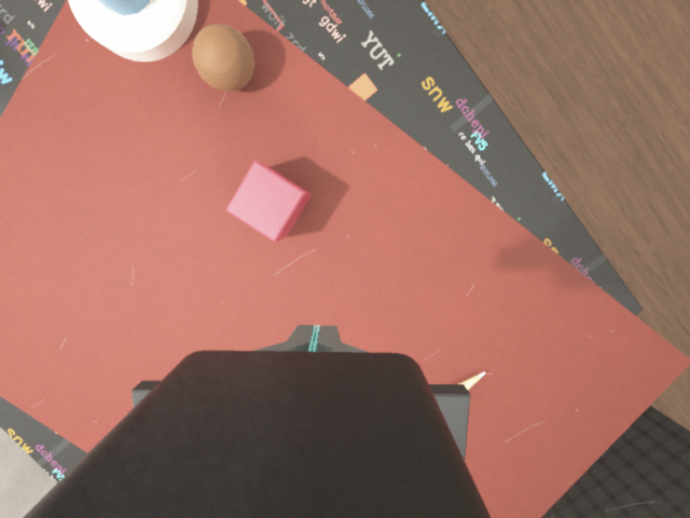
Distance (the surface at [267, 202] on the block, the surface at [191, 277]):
11 centimeters
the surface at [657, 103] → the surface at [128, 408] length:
153 centimeters
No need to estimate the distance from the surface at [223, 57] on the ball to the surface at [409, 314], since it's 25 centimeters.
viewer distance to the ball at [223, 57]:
24 centimeters
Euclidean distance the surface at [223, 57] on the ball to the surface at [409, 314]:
25 centimeters
